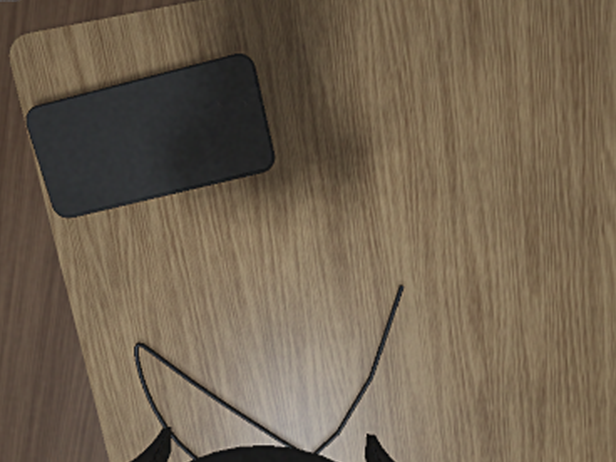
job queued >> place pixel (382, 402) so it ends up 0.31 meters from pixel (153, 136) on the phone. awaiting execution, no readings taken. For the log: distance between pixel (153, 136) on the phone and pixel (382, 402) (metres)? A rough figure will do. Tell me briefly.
0.23 meters or so.
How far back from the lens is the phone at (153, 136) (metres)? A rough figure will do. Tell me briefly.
Looks like 0.25 meters.
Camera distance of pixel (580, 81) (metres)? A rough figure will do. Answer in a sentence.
It's about 0.27 meters away.
